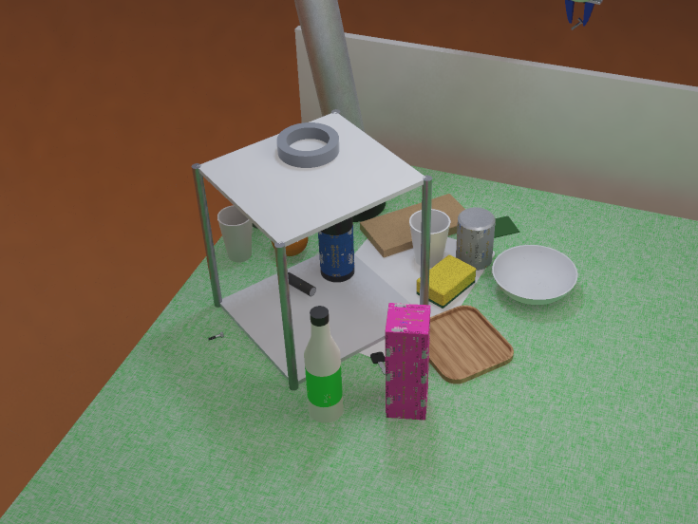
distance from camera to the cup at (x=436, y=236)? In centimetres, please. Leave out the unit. 189
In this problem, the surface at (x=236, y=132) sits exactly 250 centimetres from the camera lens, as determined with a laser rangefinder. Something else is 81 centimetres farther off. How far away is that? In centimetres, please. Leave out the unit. 331
